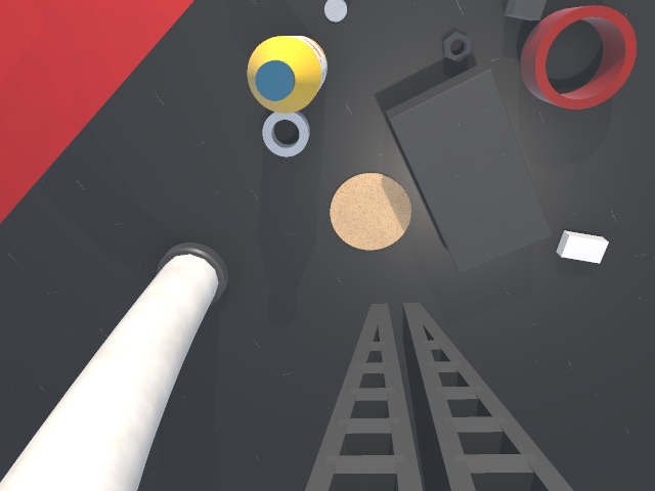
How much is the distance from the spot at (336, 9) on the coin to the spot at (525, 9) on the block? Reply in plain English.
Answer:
As the crow flies, the spot at (336, 9) on the coin to the spot at (525, 9) on the block is 19.1 cm.
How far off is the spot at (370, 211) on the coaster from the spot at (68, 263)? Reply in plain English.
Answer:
Measured point to point, the spot at (370, 211) on the coaster and the spot at (68, 263) are 41.1 cm apart.
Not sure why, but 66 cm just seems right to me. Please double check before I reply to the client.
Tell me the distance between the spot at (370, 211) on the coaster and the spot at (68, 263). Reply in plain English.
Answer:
As the crow flies, the spot at (370, 211) on the coaster to the spot at (68, 263) is 41.1 cm.
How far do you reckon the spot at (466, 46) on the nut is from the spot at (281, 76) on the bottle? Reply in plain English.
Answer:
The distance from the spot at (466, 46) on the nut to the spot at (281, 76) on the bottle is 24.2 cm.
